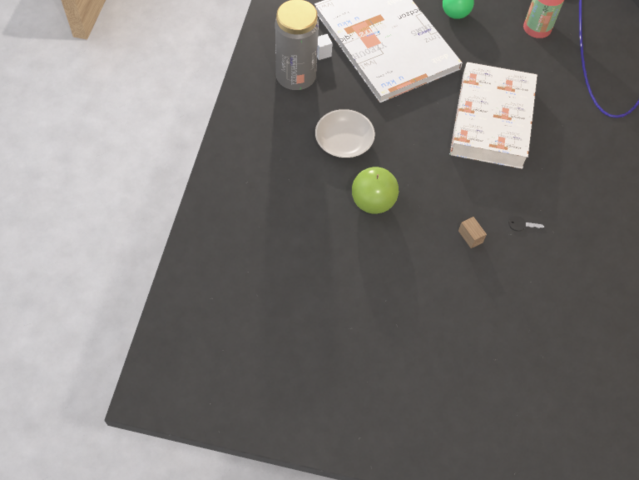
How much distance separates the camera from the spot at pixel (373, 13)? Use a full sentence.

The camera depth at the spot at pixel (373, 13) is 1.491m.

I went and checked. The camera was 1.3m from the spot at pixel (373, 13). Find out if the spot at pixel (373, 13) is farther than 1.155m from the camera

yes

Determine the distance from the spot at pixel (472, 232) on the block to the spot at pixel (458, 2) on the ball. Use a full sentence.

Measured in 3D, the distance from the spot at pixel (472, 232) on the block to the spot at pixel (458, 2) on the ball is 0.41m.

